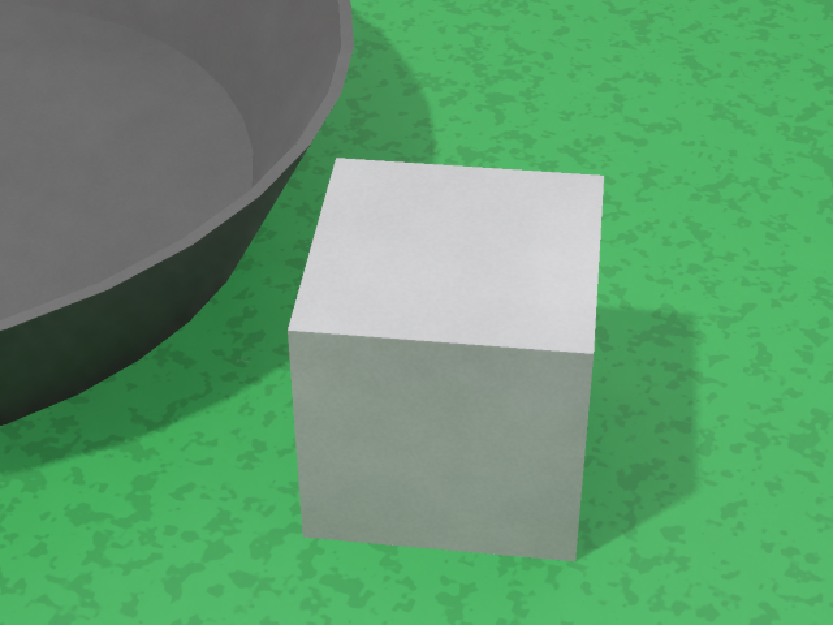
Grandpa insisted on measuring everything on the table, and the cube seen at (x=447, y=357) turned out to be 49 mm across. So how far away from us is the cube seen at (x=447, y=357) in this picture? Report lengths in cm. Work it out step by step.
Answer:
Real span = 4.9 cm (your figure)
Endpoints: (289, 345), (591, 368)
Apparent span = √((591 - 289)² + (368 - 345)²) = 303 px
Focal length ≈ 1620 px
Distance = focal length × real span / apparent span = 1620 × 4.9 / 303 = 26.2 cm
